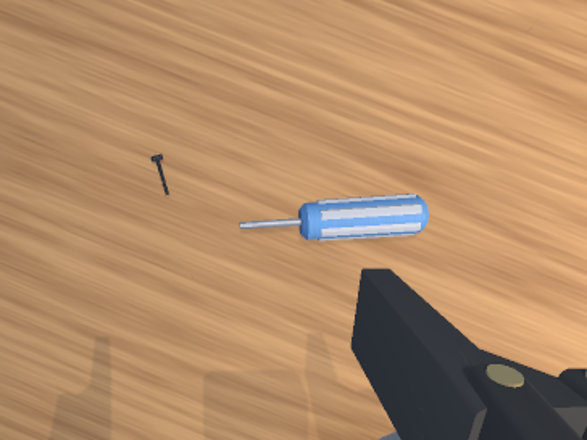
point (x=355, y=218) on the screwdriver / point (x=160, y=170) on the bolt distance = 114 mm
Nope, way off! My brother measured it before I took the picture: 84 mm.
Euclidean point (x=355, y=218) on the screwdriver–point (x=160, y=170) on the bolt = 84 mm
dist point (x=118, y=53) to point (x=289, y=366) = 159 mm
